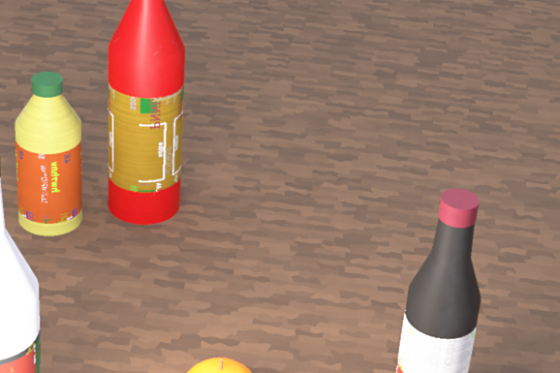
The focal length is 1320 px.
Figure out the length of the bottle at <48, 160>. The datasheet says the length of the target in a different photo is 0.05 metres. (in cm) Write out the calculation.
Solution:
Distance: about 131.2 cm
Endpoints: (47, 72), (50, 234)
Size in pixels = sqrt((50 - 47)^2 + (234 - 72)^2) = 162 px
Real size = distance * size in pixels / focal length = 131.2 * 162 / 1320 = 16.1 cm
